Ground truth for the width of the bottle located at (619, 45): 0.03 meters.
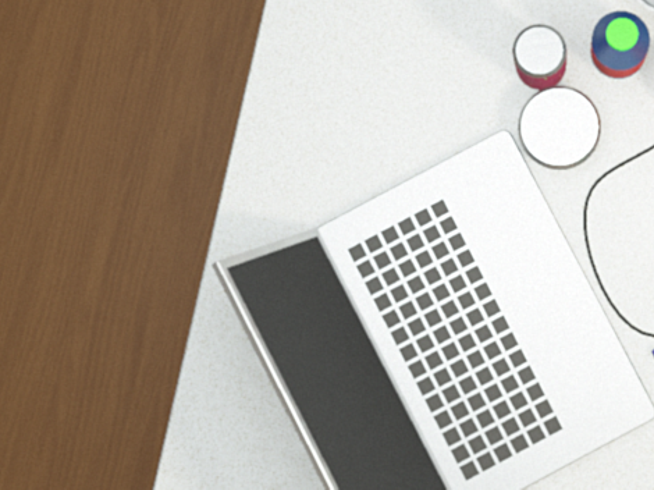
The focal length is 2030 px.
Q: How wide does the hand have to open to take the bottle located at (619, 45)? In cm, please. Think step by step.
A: True span = 3.0 cm (from the question)
So the width is 3.0 cm.
